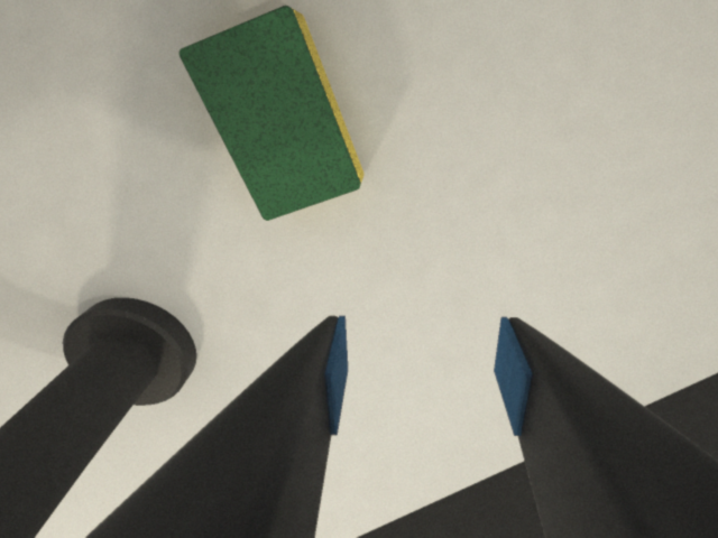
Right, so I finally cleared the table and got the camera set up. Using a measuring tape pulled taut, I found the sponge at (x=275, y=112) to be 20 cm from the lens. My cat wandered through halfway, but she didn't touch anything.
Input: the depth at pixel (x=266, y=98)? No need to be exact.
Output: roughly 20 cm
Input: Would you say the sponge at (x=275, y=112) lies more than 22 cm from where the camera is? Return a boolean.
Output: false
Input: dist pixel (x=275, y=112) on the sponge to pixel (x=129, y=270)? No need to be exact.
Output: roughly 15 cm
